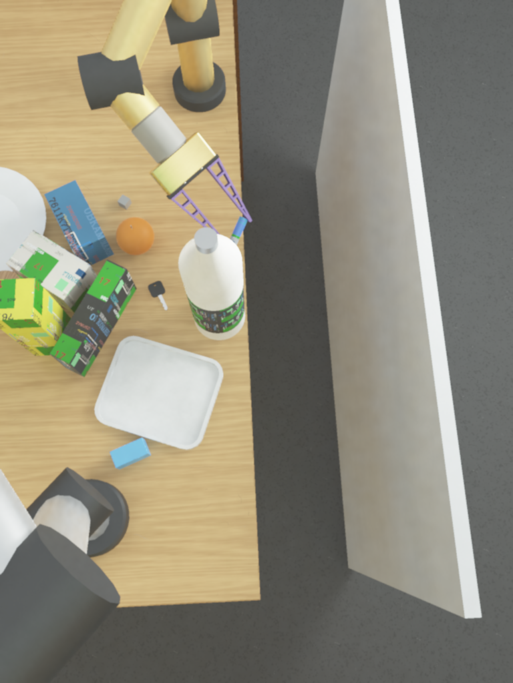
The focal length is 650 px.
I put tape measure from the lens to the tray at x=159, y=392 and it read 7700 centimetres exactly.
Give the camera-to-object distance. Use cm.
7700 centimetres can't be right. It looks like about 107.5 centimetres.

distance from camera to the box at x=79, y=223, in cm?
approximately 108.4 centimetres

